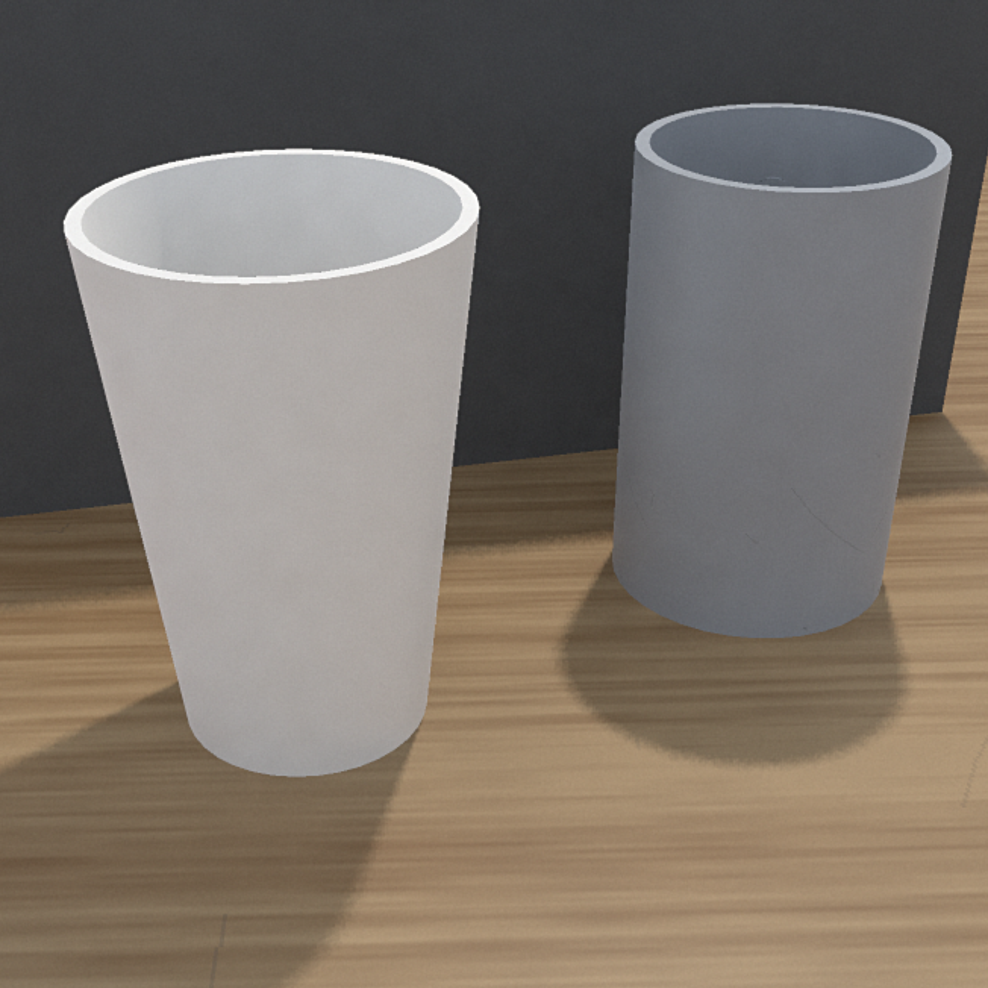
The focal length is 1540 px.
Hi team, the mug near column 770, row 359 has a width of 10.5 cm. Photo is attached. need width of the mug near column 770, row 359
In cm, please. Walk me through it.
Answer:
Physical size = 10.5 cm (your figure)
Answer: 10.5 cm
